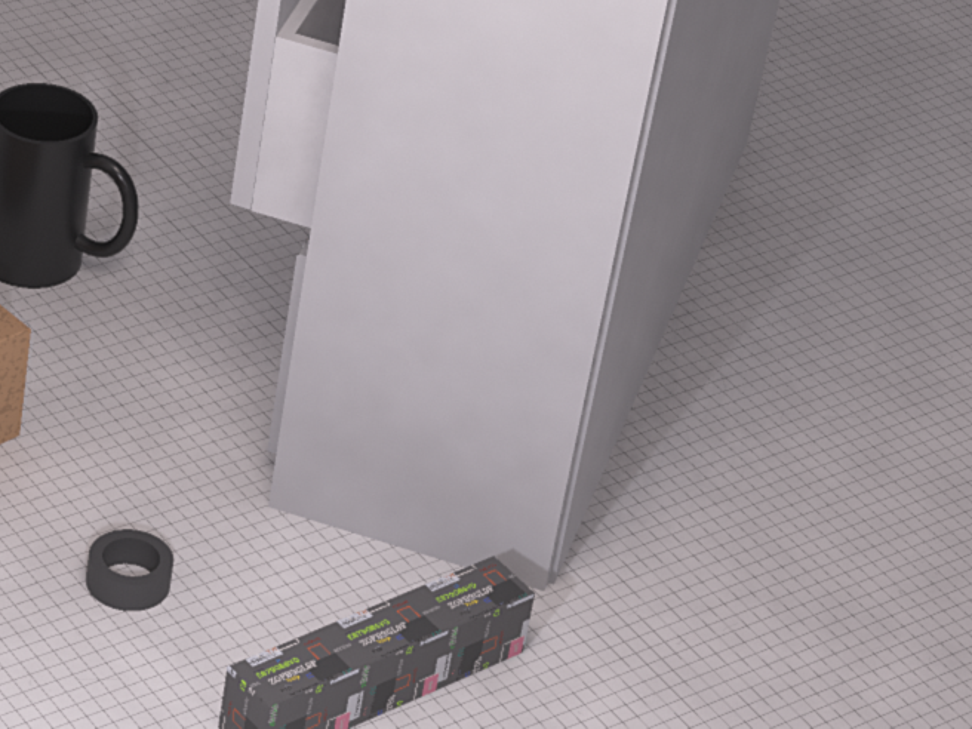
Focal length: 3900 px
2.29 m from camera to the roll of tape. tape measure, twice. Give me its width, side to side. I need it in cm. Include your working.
Distance from the camera = 229.0 cm (from the question)
Endpoints: (88, 564), (170, 576)
Span in the image = sqrt((170 - 88)^2 + (576 - 564)^2) = 83 px
Actual span = distance from the camera * span in the image / focal length = 229.0 * 83 / 3900 = 4.9 cm
